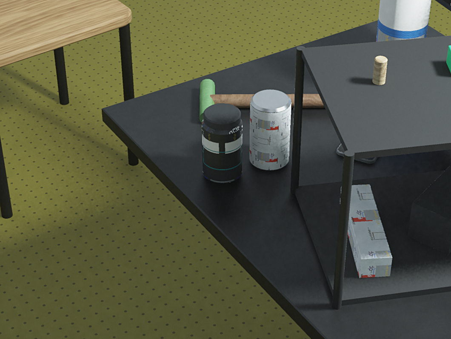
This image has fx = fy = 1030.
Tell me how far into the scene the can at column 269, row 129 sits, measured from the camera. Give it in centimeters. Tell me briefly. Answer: Somewhere near 165 centimetres.
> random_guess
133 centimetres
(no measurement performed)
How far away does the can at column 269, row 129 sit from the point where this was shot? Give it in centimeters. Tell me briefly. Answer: Roughly 165 centimetres.
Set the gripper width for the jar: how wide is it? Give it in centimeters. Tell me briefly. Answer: 6 centimetres
